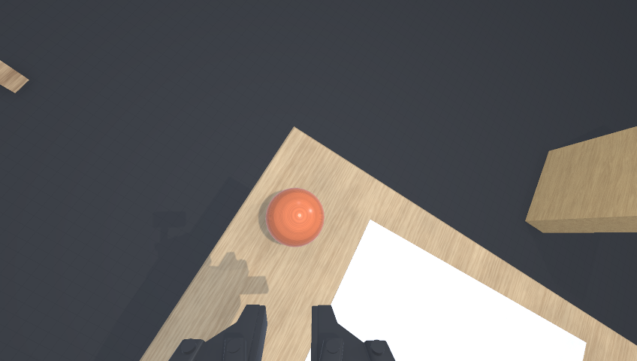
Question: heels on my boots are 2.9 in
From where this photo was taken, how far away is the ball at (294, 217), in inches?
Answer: 11.3 in

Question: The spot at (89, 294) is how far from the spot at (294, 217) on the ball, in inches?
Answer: 46.4 in

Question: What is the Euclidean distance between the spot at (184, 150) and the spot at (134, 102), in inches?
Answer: 11.5 in

